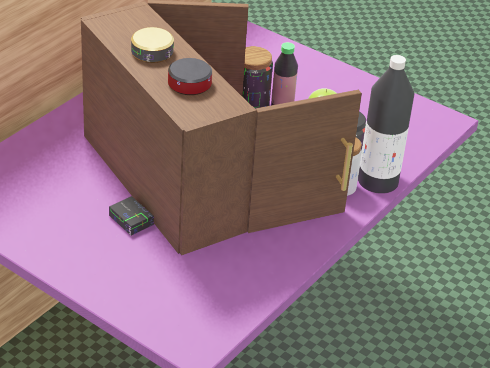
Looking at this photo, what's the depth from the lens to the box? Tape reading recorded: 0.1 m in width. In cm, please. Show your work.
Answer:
Physical size ≈ 10.0 cm, as given
Edges: (117, 202), (145, 228)
Size in pixels = √((145 - 117)² + (228 - 202)²) = 38 px
Focal length ≈ 1160 px
Distance = focal length × physical size / size in pixels = 1160 × 10.0 / 38 = 305.3 cm
